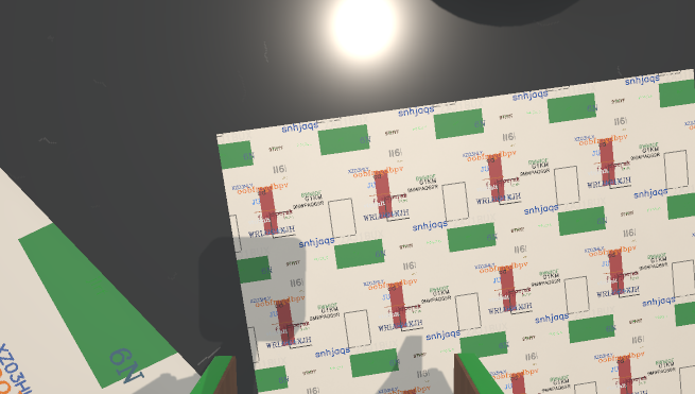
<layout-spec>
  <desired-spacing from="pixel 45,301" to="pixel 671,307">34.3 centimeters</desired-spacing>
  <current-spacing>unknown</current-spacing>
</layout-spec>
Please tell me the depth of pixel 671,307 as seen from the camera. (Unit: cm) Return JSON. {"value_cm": 21}
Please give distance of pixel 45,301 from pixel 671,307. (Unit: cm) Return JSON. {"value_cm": 28.1}
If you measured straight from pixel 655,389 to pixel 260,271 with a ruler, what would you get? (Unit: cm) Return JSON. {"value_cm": 19.1}
